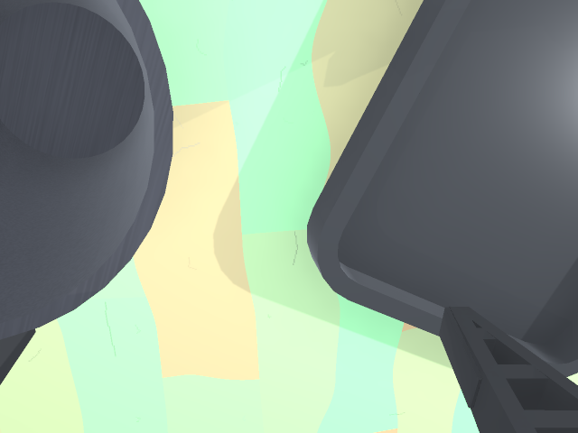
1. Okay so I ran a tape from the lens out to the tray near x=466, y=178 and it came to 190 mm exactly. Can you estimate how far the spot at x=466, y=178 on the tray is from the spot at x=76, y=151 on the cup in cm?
14.8 centimeters
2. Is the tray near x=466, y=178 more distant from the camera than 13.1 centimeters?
yep
